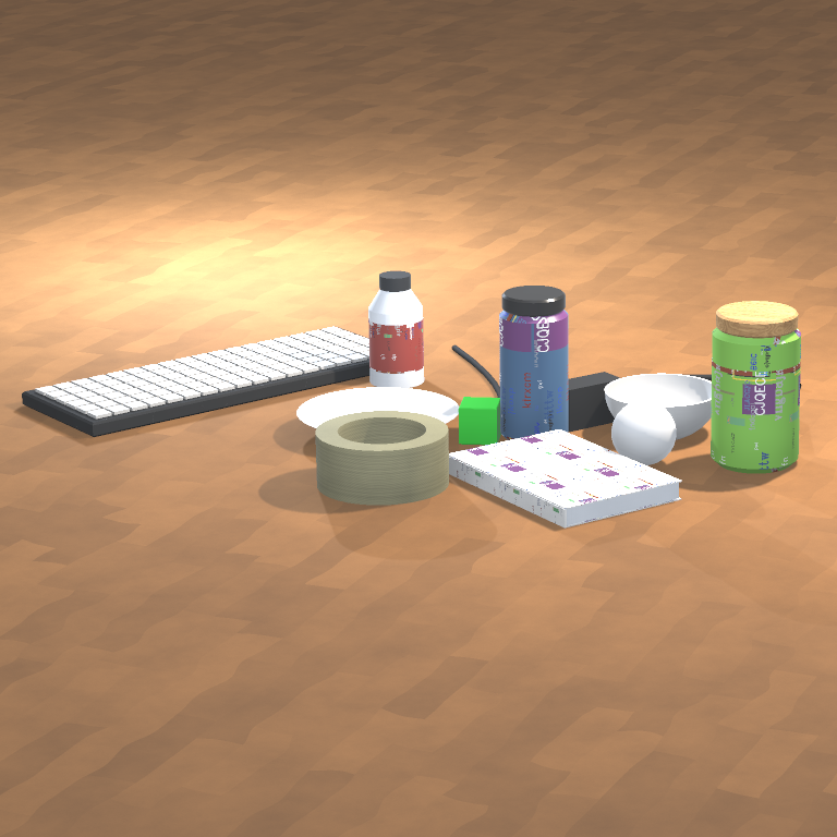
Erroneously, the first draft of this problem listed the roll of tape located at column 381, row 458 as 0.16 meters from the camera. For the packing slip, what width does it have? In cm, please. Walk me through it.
Depth ≈ 242.7 cm
Opposite edges: (316, 458), (448, 458)
Apparent size = 448 - 316 = 132 px
Focal length ≈ 2860 px
Actual size = depth × apparent size / focal length = 242.7 × 132 / 2860 = 11.2 cm
